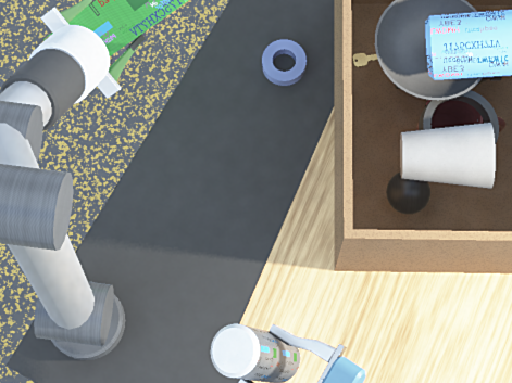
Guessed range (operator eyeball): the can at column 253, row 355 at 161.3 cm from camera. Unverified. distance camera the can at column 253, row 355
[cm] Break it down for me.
True span ≈ 5.2 cm
Edges: (251, 380), (259, 328)
Span in pixels = √((259 − 251)² + (380 − 328)²) = 53 px
Focal length ≈ 1180 px
Depth = focal length × true span / span in pixels = 1180 × 5.2 / 53 = 115.8 cm
